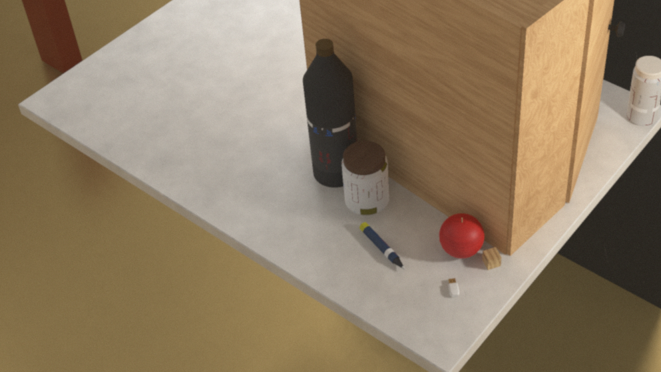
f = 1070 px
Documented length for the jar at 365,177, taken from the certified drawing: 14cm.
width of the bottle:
9cm.
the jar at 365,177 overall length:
14cm.
